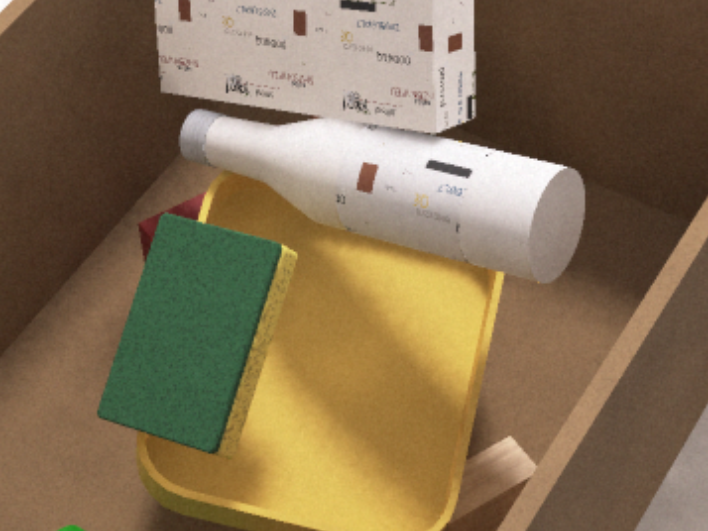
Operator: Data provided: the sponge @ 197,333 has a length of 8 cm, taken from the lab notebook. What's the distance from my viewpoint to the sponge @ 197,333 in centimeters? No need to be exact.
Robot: roughly 70 cm
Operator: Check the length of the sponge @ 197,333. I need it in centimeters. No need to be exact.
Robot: 8 cm
